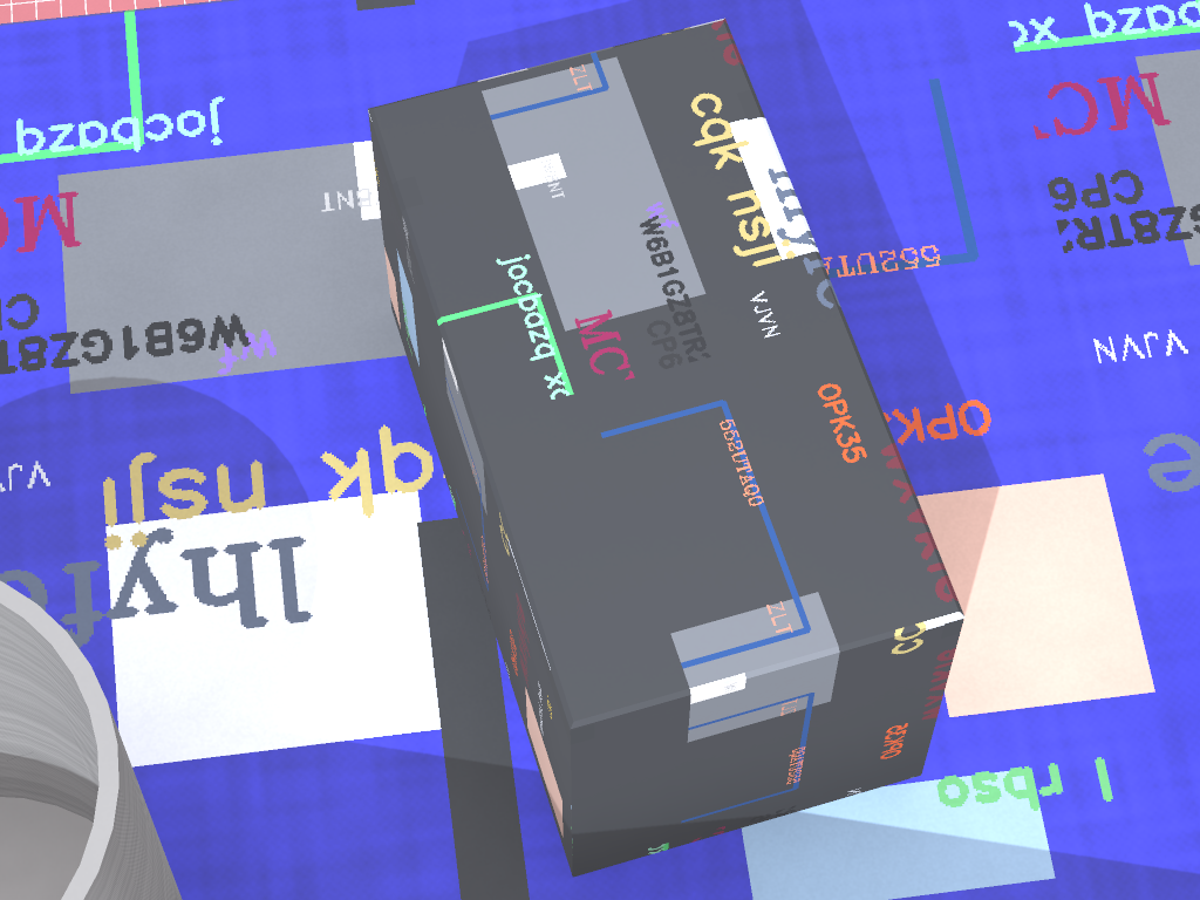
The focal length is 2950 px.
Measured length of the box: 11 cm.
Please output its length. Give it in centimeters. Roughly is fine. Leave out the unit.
11

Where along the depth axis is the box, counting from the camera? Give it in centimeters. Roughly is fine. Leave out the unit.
38

